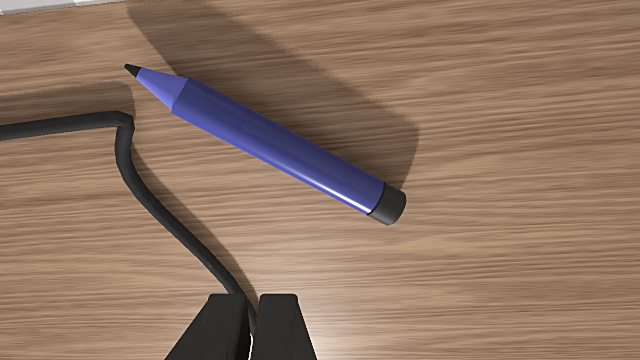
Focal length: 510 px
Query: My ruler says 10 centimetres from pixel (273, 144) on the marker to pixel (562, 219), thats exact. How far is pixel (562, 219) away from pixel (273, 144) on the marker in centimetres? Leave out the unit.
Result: 10
